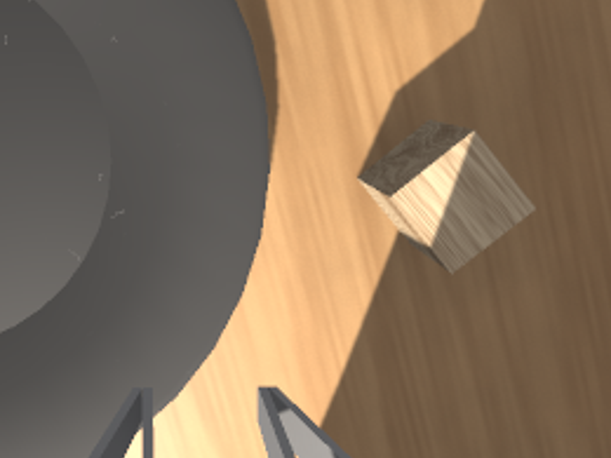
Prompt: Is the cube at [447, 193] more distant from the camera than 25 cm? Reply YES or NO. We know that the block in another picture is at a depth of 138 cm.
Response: NO

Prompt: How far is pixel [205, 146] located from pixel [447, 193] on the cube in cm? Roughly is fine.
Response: 7

